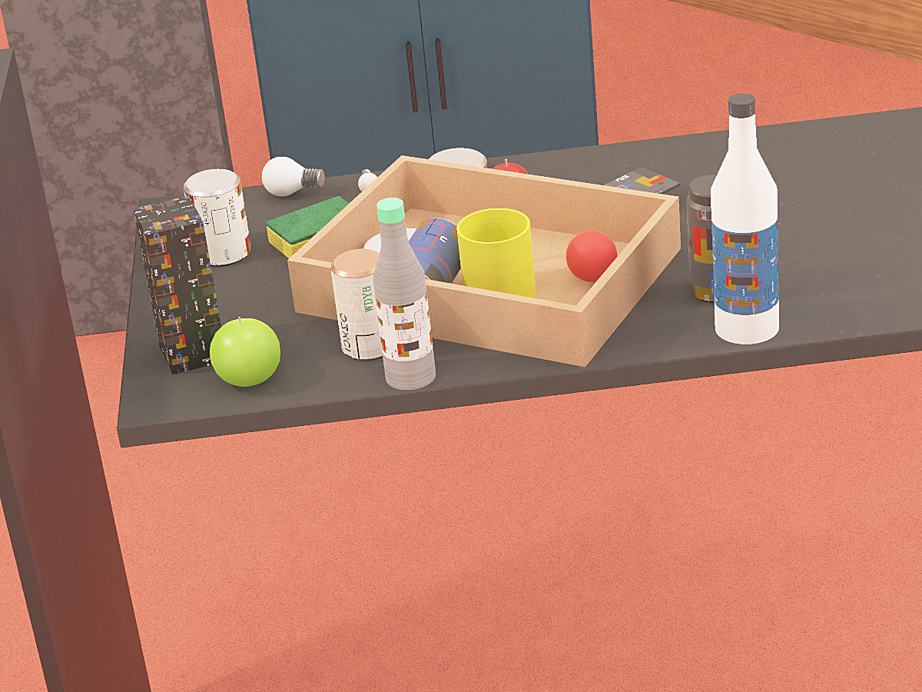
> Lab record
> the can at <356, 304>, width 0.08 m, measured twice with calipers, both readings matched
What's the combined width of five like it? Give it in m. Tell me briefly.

Going by the figure you gave, it's 0.4 m.

